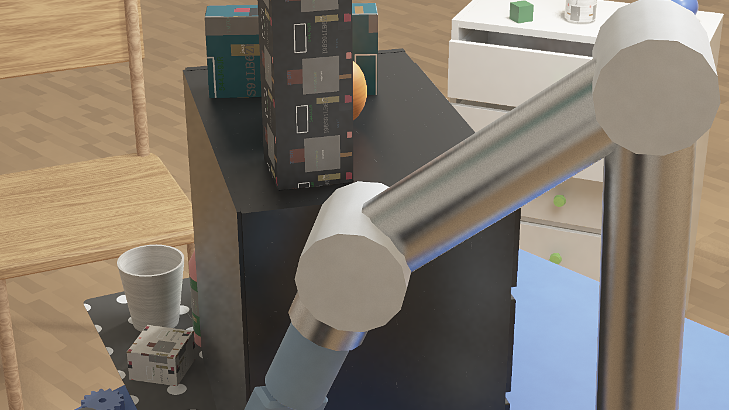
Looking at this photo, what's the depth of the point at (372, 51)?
Depth: 134 centimeters.

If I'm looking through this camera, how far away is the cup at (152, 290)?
Estimated at 159.8 centimeters.

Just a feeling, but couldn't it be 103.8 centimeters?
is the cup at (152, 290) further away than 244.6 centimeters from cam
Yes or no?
No

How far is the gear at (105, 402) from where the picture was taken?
Depth: 147.6 centimeters.

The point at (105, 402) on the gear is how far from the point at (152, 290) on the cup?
Estimated: 17.3 centimeters.

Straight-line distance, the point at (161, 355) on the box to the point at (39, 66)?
roughly 134.8 centimeters

